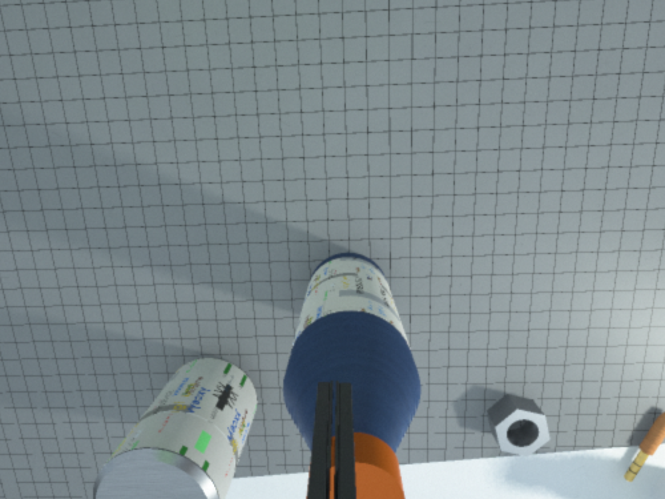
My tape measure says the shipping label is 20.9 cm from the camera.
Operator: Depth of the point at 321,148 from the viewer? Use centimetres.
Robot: 28.3
